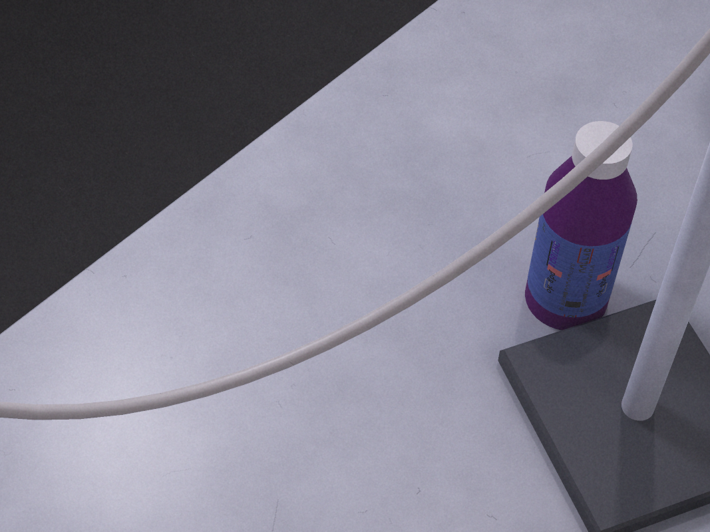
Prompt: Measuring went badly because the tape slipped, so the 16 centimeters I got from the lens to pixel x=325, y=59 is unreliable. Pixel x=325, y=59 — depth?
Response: 210.7 centimeters

